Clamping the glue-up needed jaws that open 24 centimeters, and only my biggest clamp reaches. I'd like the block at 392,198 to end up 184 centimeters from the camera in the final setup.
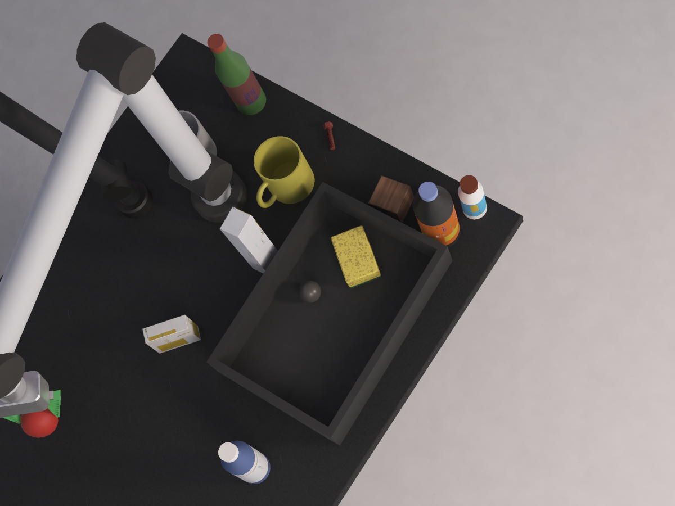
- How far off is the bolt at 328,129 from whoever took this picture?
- about 214 centimeters
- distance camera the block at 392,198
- about 202 centimeters
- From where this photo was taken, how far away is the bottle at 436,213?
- about 189 centimeters
